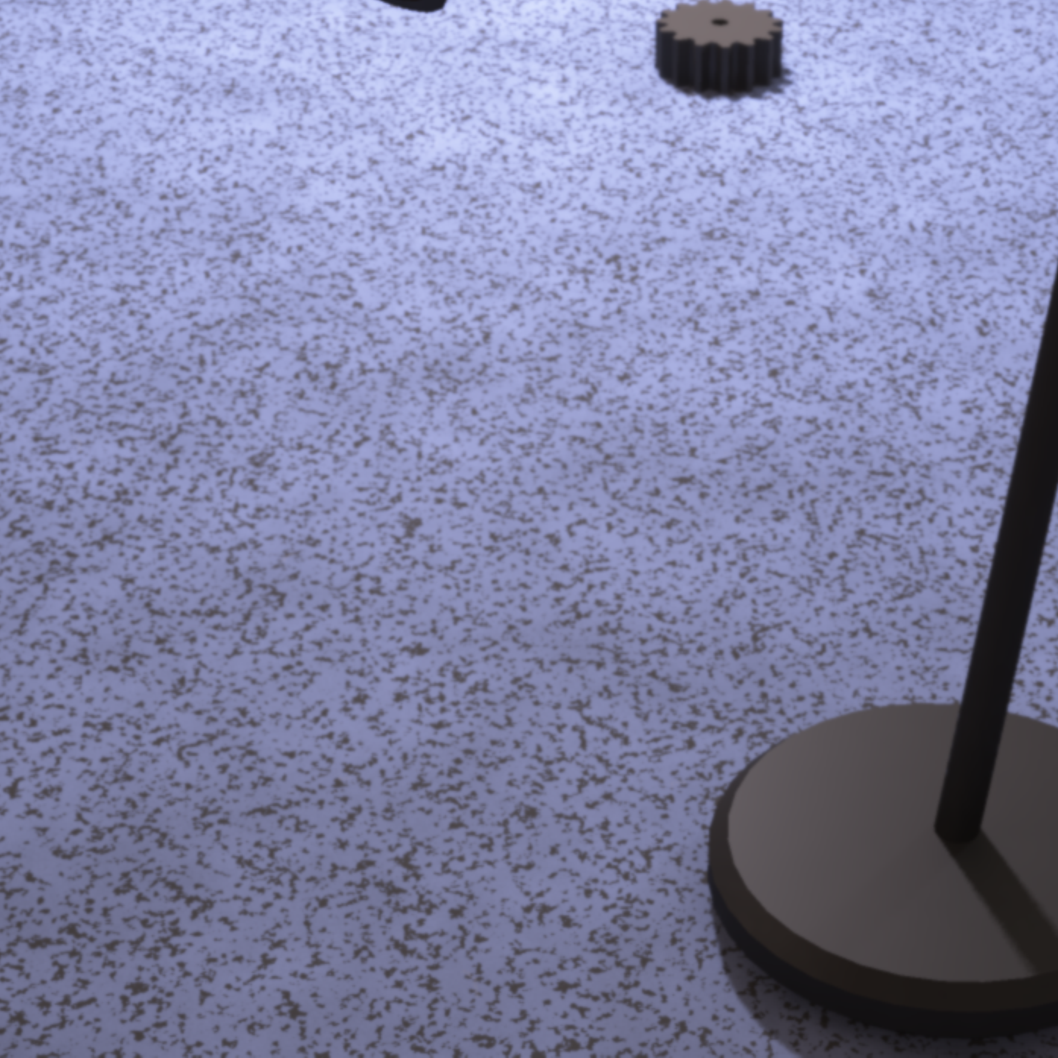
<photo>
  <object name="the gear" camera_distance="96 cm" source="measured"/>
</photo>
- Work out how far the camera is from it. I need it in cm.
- 96 cm
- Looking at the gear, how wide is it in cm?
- Around 4.3 cm
